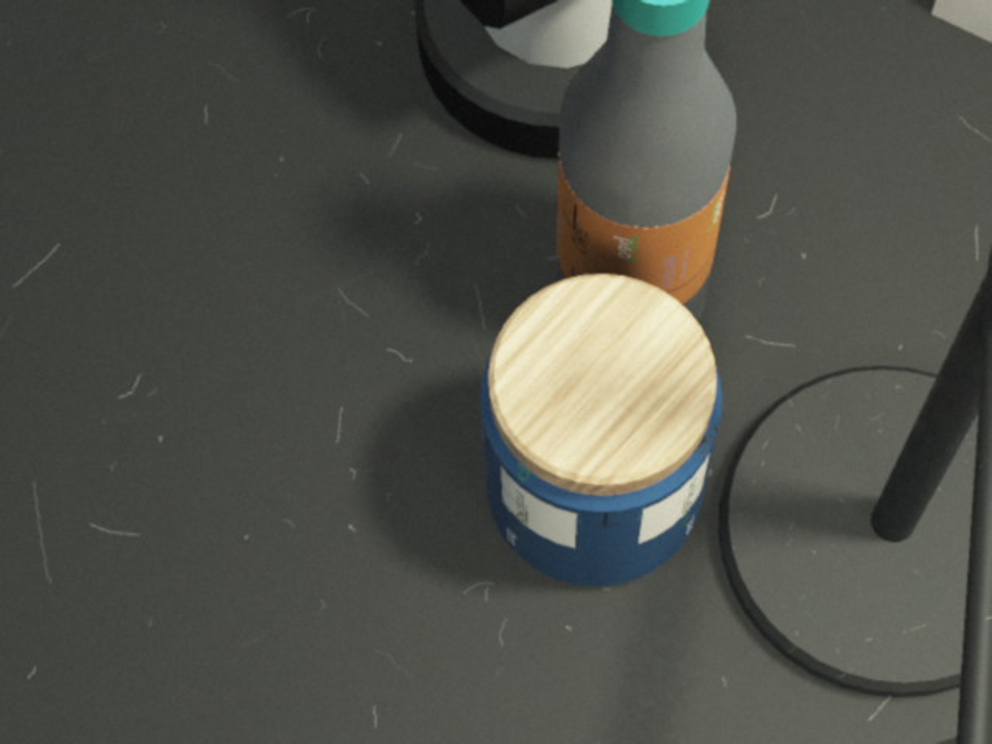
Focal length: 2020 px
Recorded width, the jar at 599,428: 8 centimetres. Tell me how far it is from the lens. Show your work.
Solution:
Real span = 8.0 cm (given)
Endpoints: (482, 430), (716, 430)
Span in pixels = 716 − 482 = 234 px
Distance = focal length × real span / span in pixels = 2020 × 8.0 / 234 = 69.1 cm
